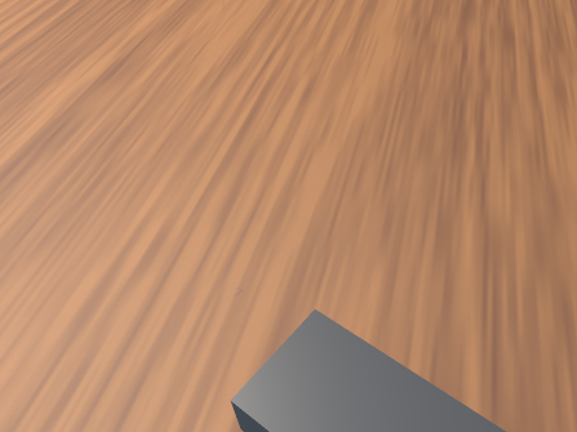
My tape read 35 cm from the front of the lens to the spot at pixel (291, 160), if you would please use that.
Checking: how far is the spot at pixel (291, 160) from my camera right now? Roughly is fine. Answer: 35 cm
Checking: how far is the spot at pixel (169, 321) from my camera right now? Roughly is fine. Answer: 27 cm
